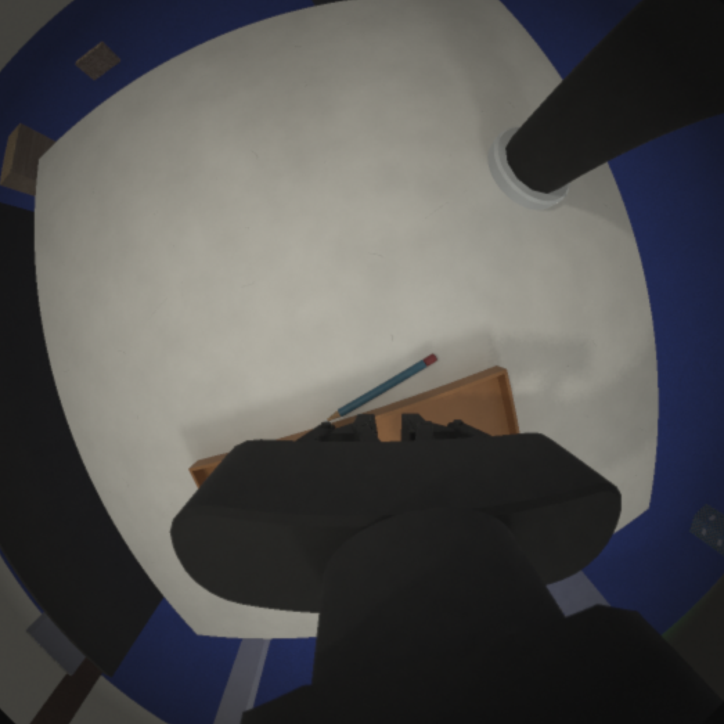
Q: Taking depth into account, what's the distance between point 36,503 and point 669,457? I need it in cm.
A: 237.2 cm
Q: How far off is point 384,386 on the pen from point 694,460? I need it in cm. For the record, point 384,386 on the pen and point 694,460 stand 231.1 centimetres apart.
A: 231.1 cm
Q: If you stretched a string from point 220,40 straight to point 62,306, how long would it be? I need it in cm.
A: 39.3 cm
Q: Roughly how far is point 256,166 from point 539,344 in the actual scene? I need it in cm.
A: 32.1 cm
